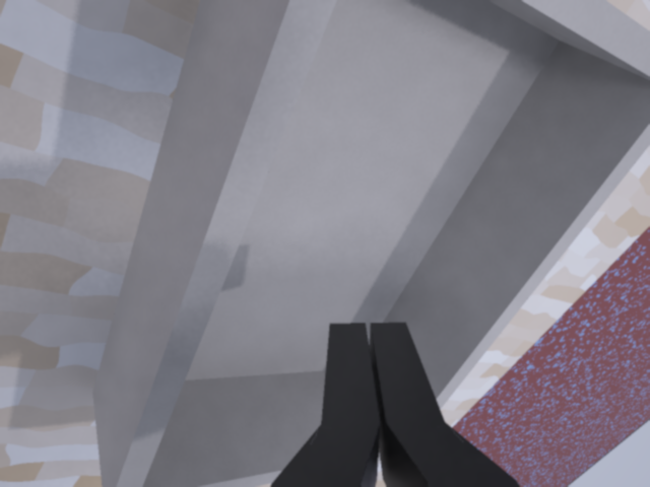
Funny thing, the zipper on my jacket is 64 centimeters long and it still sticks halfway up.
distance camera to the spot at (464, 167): 14.9 centimeters.
